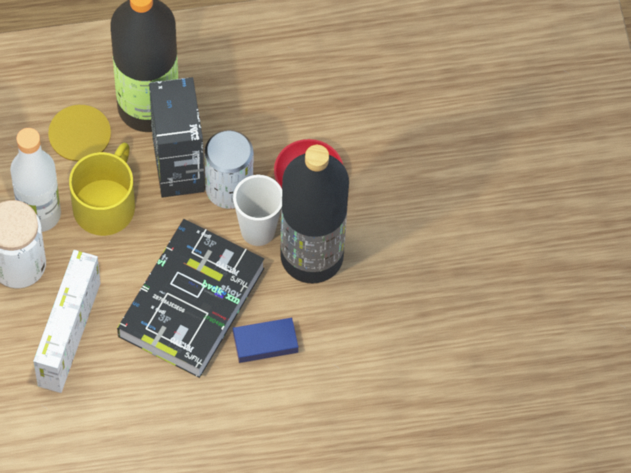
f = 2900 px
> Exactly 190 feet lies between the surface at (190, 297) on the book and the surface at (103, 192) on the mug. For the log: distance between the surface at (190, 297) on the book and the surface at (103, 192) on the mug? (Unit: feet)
About 0.7 feet, going by the photo. Is 190 feet a typo?
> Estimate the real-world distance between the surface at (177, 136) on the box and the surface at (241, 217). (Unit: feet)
0.5 feet
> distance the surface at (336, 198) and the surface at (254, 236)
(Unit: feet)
0.8 feet
